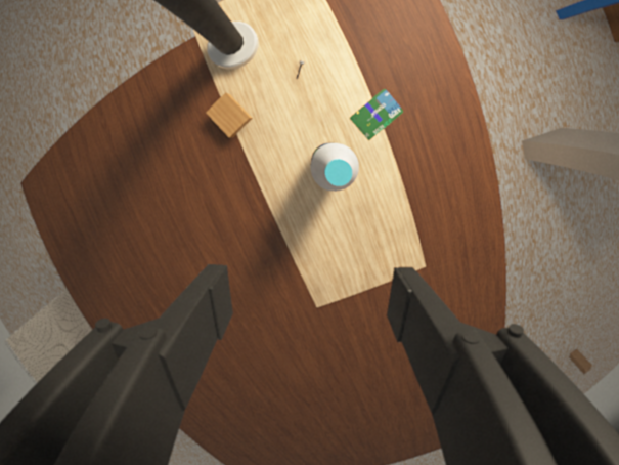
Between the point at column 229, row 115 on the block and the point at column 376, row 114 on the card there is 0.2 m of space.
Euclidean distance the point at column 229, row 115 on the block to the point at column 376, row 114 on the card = 0.2 m
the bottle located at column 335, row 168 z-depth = 0.24 m
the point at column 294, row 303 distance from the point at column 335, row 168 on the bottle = 0.28 m
